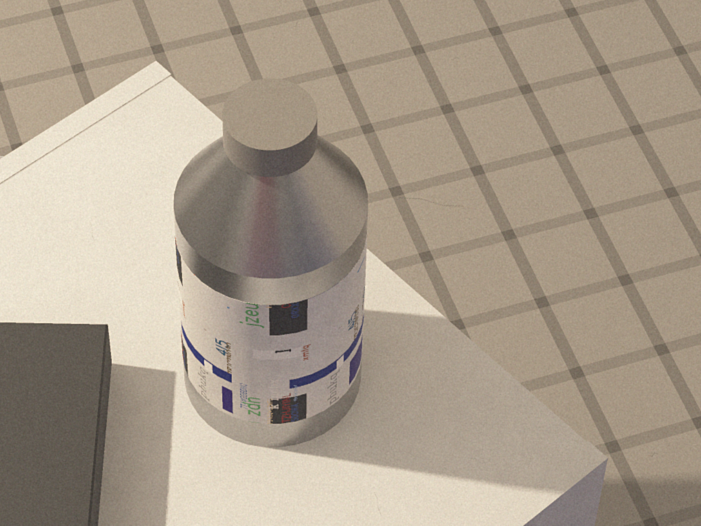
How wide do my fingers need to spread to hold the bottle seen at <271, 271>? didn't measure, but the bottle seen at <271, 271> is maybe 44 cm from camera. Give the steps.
Depth ≈ 76.8 cm
Edge pixels: (176, 263), (366, 263)
Size in the image = 366 − 176 = 190 px
Focal length ≈ 2320 px
Actual size = depth × size in the image ÷ focal length = 76.8 × 190 ÷ 2320 = 6.3 cm
